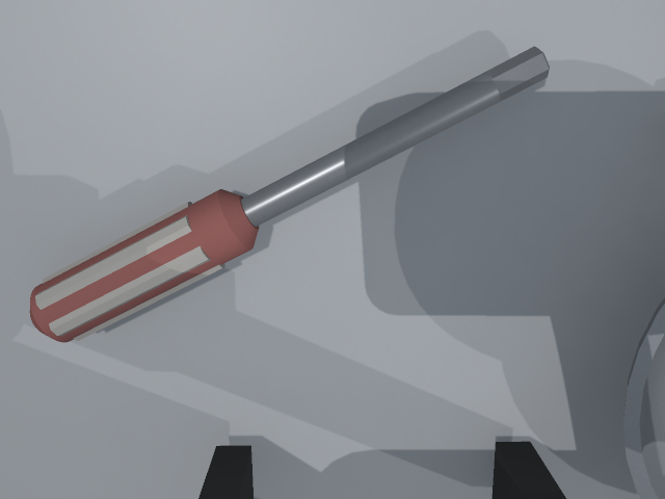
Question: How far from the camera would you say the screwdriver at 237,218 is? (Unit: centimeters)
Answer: The screwdriver at 237,218 sits about 10.8 cm away.

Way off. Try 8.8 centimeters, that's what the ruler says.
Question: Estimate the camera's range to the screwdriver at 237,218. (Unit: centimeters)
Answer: 8.8 cm.

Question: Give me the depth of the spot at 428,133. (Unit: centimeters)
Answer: 8.6 cm from the camera.

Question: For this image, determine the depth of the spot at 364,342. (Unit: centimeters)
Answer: The camera is 10.3 cm from the spot at 364,342.

